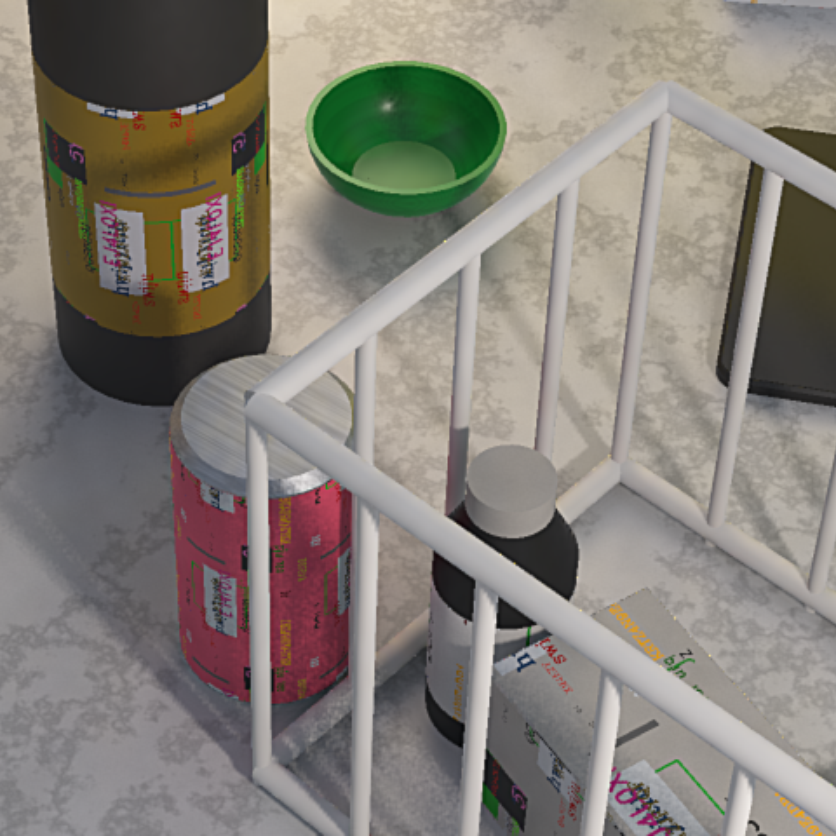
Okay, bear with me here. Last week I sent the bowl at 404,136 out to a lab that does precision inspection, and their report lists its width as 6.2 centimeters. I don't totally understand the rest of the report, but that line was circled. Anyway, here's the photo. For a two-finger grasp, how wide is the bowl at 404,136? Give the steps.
True span = 6.2 cm (as stated)
Answer: 6.2 cm
